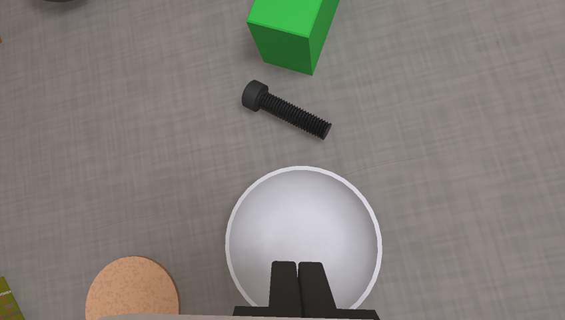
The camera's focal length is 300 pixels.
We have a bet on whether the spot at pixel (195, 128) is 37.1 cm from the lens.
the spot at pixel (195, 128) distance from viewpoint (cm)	27.5
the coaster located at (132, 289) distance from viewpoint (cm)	25.9
